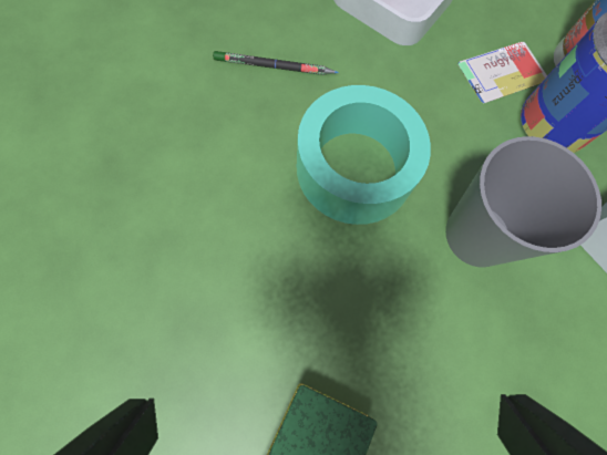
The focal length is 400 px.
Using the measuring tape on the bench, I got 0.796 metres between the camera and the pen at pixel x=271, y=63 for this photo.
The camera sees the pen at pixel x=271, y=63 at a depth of 0.796 metres.
